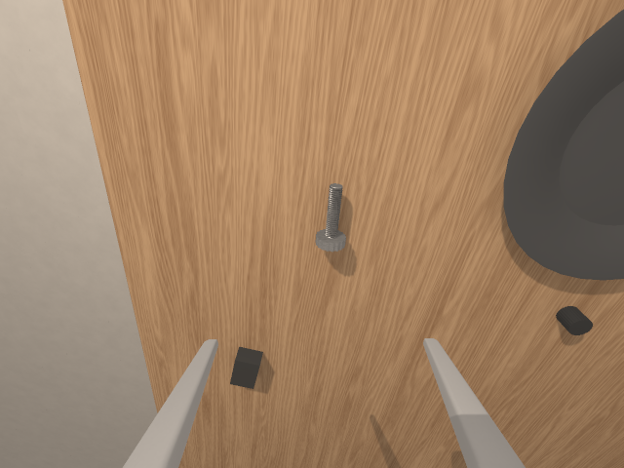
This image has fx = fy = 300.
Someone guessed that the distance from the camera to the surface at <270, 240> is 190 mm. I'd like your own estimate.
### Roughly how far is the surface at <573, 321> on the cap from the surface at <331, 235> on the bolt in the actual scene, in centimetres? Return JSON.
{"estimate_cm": 23.1}

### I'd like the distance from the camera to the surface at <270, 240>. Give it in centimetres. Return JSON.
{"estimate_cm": 25.7}

